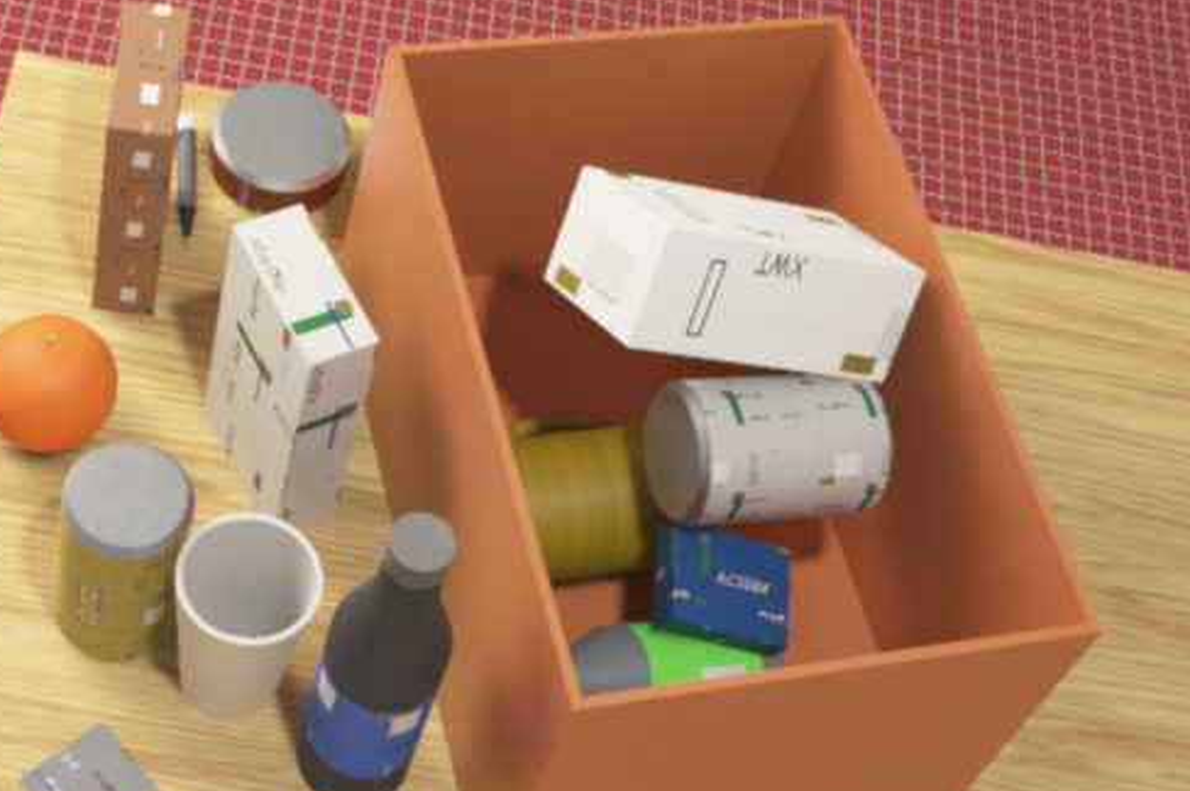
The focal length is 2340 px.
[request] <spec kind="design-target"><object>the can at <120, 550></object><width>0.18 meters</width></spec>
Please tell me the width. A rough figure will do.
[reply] 0.06 meters
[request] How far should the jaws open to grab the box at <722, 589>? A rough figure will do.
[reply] 0.07 meters
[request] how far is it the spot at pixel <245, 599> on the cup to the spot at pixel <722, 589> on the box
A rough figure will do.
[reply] 0.25 meters
